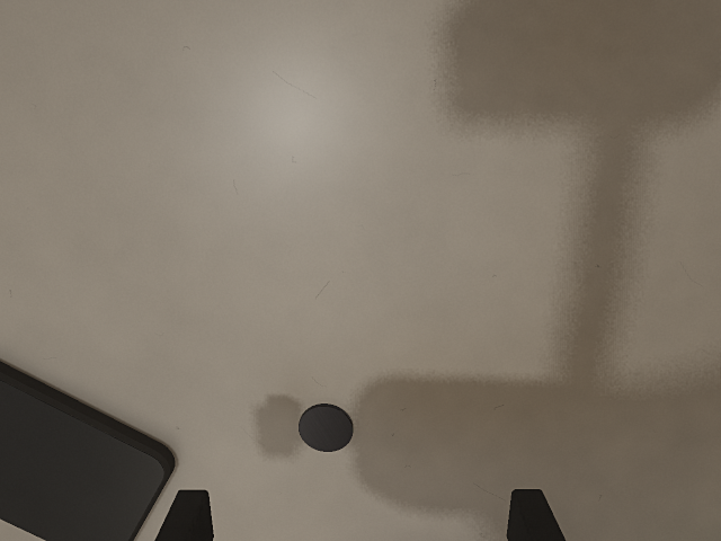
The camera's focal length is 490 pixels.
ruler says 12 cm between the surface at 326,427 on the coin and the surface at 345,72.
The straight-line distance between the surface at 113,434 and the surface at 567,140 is 18 cm.
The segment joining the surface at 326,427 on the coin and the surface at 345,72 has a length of 12 cm.
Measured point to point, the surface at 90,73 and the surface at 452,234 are 12 cm apart.
